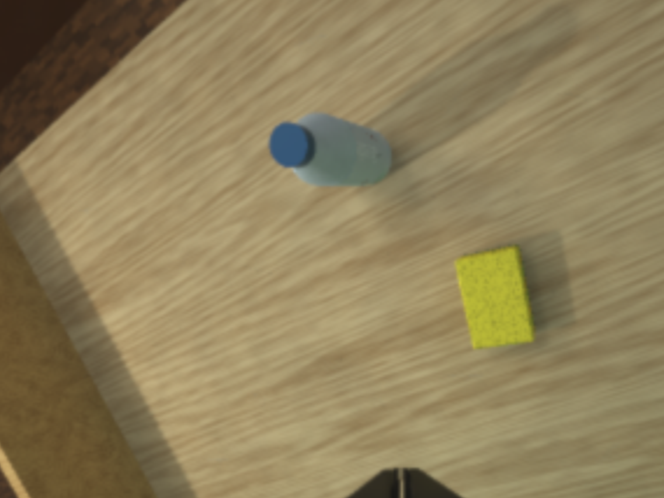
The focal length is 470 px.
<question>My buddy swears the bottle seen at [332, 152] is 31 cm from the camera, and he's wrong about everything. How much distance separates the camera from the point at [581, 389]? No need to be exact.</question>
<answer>about 41 cm</answer>
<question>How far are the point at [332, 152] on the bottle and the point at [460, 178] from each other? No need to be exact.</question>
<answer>about 14 cm</answer>
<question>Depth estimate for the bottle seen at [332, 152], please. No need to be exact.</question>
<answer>about 36 cm</answer>
